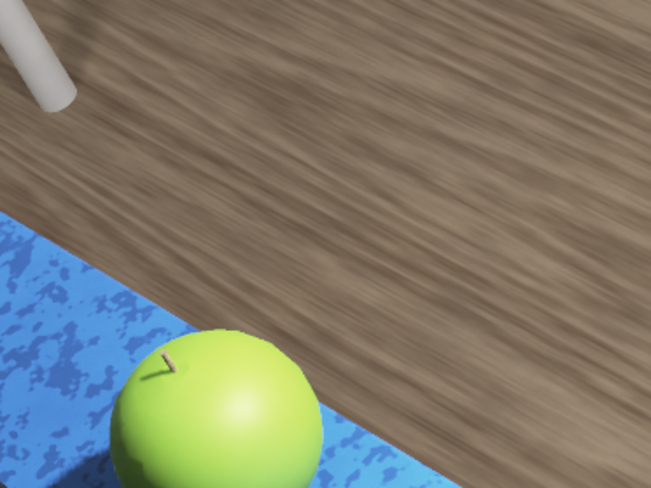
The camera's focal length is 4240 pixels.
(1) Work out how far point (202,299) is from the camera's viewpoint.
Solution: Approx. 9 feet
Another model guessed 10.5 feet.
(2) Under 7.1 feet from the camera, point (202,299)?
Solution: No
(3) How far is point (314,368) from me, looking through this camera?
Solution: Approx. 8.7 feet
